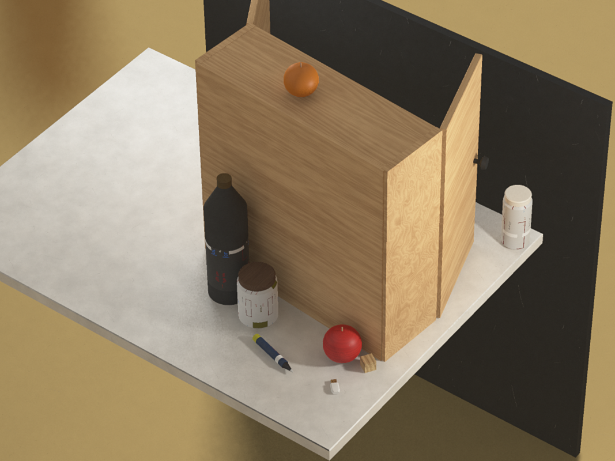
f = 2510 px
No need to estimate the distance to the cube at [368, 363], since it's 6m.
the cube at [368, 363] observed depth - 6m.
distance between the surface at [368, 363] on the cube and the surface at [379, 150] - 0.6m.
